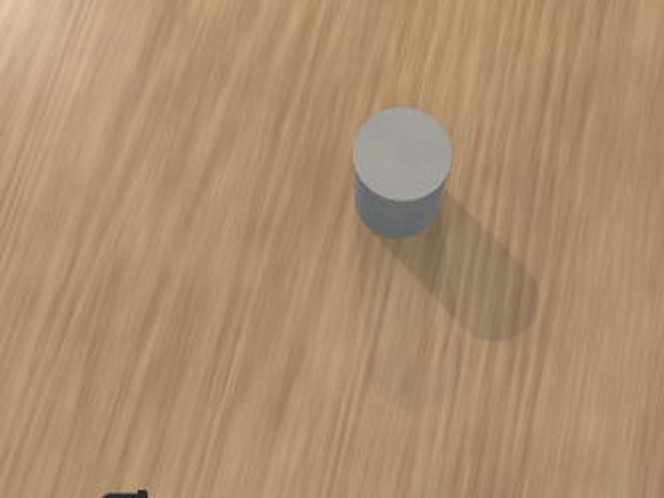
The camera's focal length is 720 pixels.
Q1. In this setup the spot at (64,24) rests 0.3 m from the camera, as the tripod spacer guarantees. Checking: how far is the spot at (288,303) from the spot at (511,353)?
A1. It comes to 0.084 m.

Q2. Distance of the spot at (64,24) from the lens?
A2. The depth is 0.3 m.

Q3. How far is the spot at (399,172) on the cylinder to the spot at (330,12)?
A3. 0.099 m

